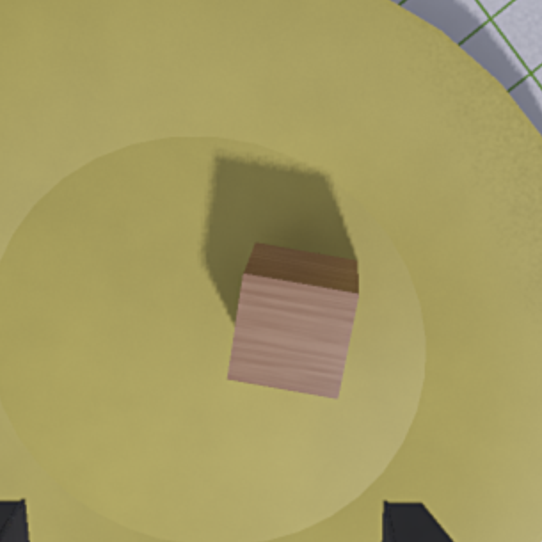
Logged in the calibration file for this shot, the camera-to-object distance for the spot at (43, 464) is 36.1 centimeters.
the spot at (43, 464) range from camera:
36.1 centimeters
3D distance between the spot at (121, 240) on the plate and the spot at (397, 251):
10.4 centimeters
